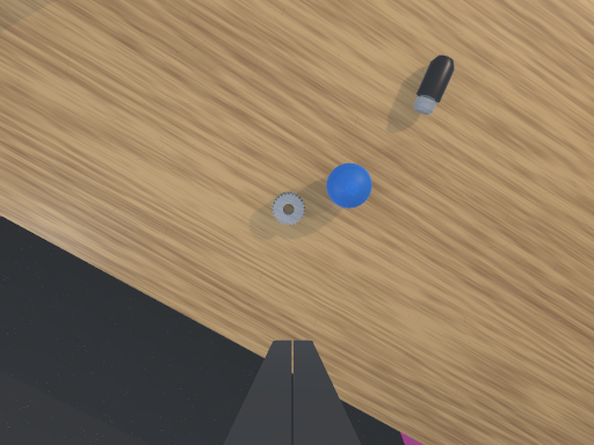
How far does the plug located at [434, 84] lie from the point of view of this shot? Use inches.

13 inches

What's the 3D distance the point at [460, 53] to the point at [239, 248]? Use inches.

11.2 inches

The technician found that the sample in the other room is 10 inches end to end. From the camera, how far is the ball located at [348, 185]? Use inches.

12.9 inches

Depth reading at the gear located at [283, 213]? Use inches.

14.2 inches

